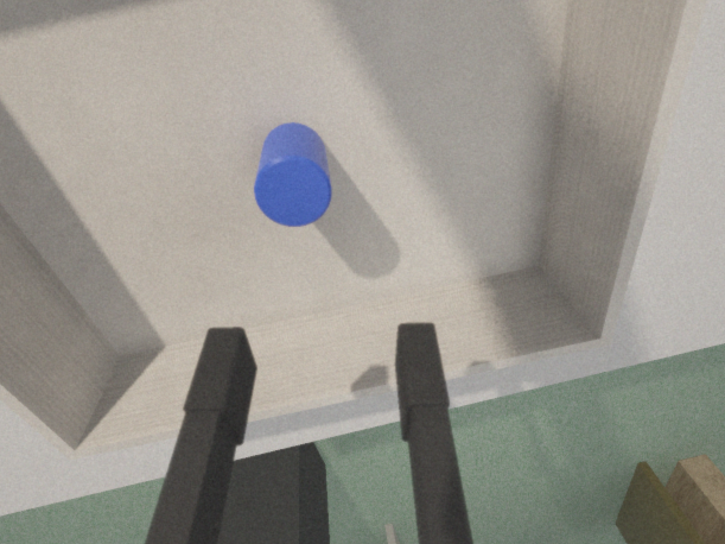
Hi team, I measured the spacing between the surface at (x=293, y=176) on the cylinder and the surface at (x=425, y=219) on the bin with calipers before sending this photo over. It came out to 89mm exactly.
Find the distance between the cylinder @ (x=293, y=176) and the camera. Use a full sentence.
Along the camera's viewing axis, the cylinder @ (x=293, y=176) is 145mm out.

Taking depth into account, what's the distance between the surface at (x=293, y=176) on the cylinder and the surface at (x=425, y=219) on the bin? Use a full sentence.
Measured point to point, the surface at (x=293, y=176) on the cylinder and the surface at (x=425, y=219) on the bin are 89mm apart.

